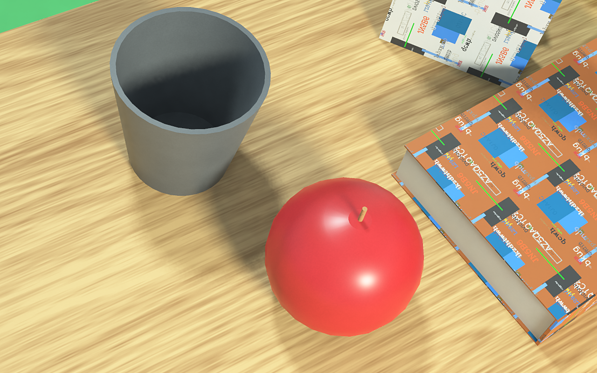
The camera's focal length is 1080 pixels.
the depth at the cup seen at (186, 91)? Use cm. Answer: 61.5 centimeters.
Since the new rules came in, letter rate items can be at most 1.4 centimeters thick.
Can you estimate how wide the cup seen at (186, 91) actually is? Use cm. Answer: 7.9 centimeters.
